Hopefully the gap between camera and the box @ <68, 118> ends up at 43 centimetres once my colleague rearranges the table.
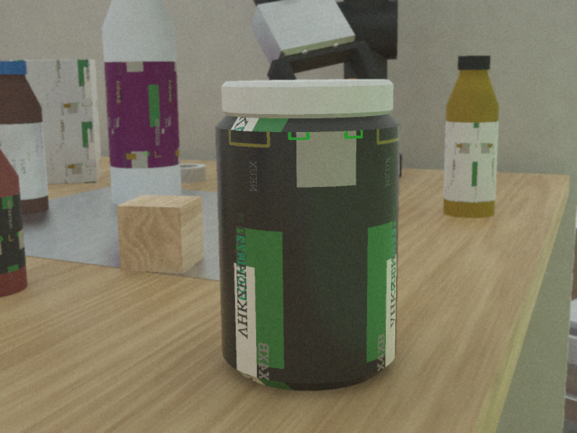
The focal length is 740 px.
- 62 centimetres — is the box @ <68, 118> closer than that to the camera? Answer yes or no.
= no
